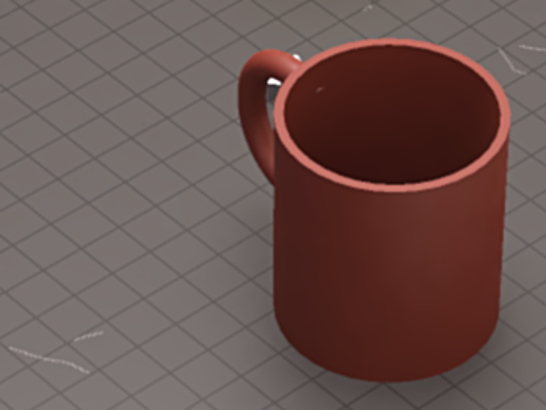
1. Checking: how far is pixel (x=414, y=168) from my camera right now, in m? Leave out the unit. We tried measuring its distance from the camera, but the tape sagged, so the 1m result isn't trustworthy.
1.3
